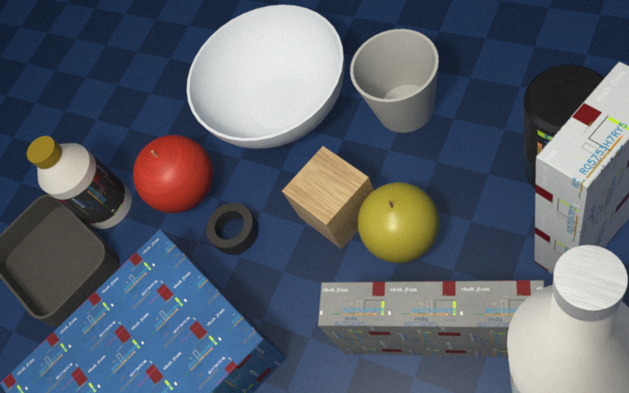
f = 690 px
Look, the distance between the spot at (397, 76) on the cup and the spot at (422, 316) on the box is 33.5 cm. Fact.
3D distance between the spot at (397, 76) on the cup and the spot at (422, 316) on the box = 33.5 cm
